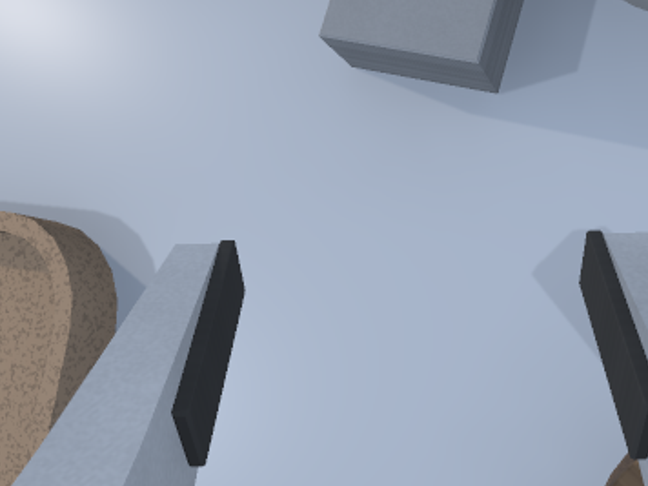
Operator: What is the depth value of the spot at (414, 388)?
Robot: The spot at (414, 388) sits about 171 millimeters away.
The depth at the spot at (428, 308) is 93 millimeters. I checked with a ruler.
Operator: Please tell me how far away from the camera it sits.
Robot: 93 millimeters.
